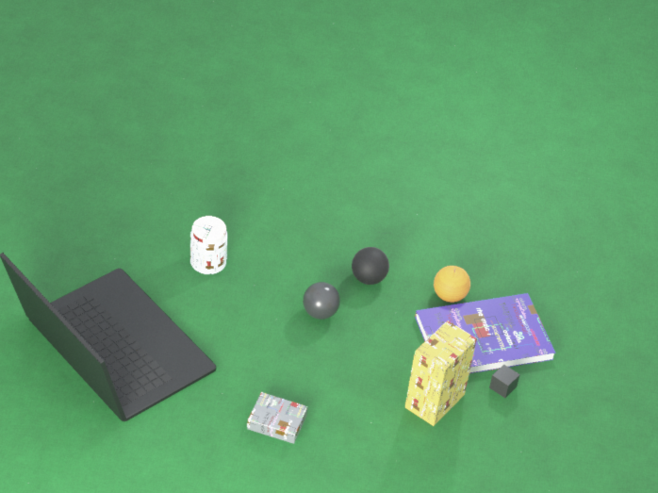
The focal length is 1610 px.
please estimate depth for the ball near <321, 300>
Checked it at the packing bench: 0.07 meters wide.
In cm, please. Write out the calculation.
Actual size ≈ 7.0 cm (your figure)
Opposite edges: (303, 300), (339, 300)
Size in the image = 339 - 303 = 36 px
Distance from the camera = focal length * actual size / size in the image = 1610 * 7.0 / 36 = 313.1 cm
